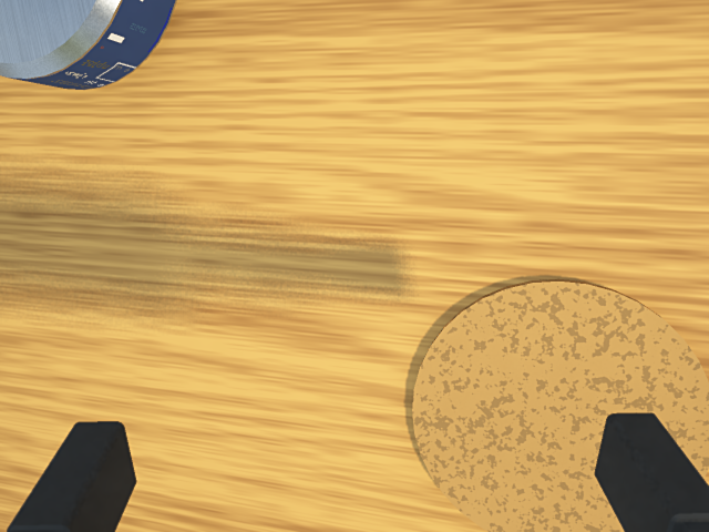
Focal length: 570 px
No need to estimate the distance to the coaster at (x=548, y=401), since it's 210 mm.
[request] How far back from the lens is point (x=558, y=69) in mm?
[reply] That's 196 mm.
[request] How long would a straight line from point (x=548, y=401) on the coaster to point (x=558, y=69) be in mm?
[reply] I get 119 mm.
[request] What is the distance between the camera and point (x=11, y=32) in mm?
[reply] The depth is 202 mm.
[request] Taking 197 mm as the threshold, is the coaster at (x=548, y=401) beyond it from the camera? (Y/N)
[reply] Y
